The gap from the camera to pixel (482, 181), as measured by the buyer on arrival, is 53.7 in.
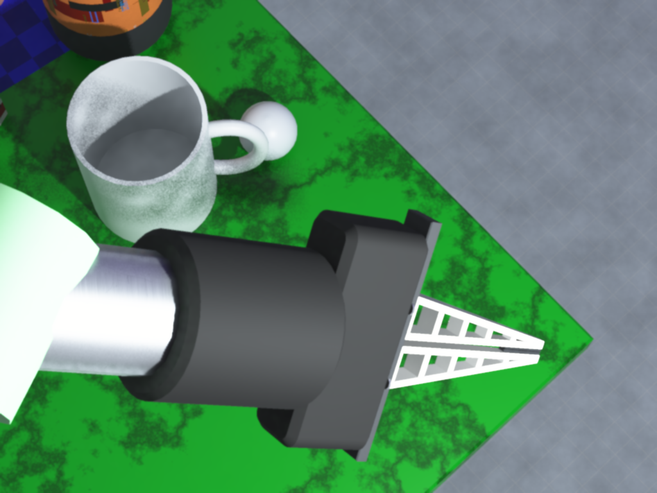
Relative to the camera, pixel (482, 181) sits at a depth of 53.7 in.
